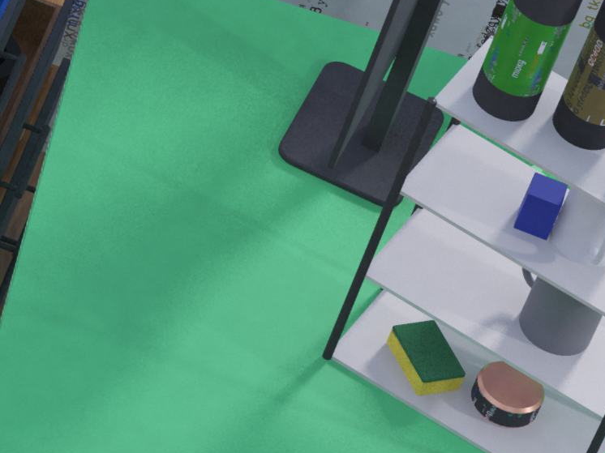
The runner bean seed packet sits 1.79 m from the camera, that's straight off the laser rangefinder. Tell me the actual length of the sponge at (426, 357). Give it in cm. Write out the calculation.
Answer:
Depth ~ 521.8 cm
Opposite edges: (406, 323), (445, 391)
Size in the image = sqrt((445 - 406)**2 + (391 - 323)**2) = 78 px
Focal length ~ 4330 px
Real size = depth * size in the image / focal length = 521.8 * 78 / 4330 = 9.4 cm
